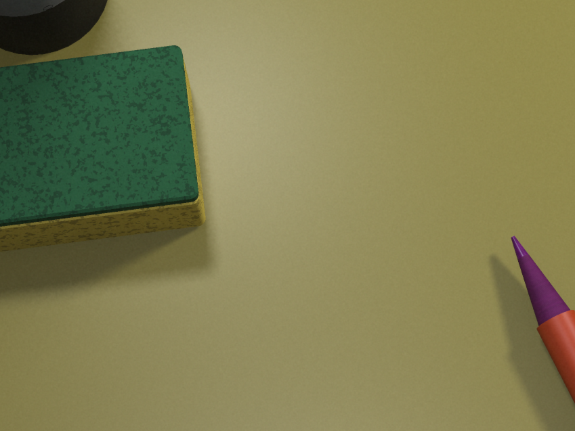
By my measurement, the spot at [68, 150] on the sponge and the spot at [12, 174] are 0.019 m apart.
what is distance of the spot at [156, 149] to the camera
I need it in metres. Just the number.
0.572

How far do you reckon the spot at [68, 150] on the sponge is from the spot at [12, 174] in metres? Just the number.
0.019

